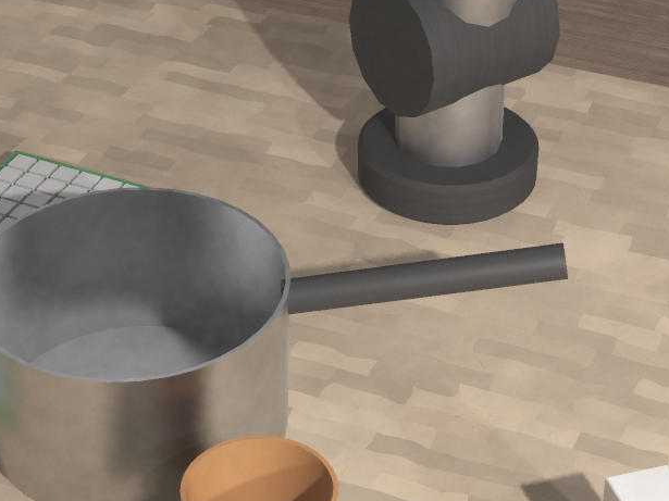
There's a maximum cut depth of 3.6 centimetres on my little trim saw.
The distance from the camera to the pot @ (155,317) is 131.2 centimetres.
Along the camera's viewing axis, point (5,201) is 141.6 centimetres out.
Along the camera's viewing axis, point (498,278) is 115.4 centimetres out.
